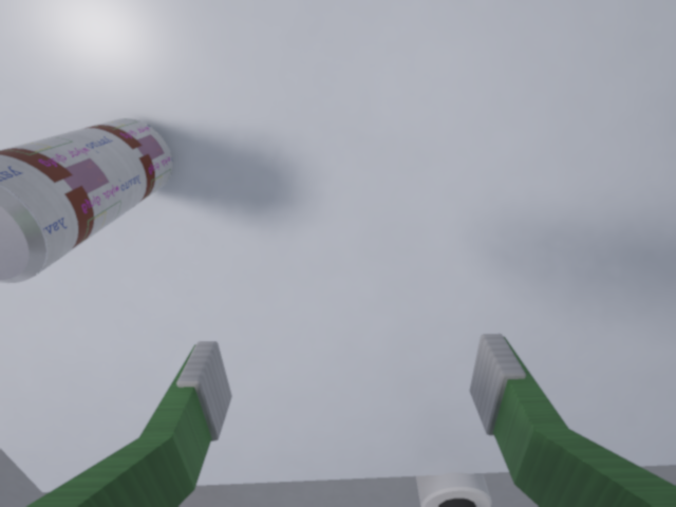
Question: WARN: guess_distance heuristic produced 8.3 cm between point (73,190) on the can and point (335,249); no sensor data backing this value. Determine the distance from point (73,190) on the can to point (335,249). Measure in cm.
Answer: 18.1 cm

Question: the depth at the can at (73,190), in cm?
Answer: 16.5 cm

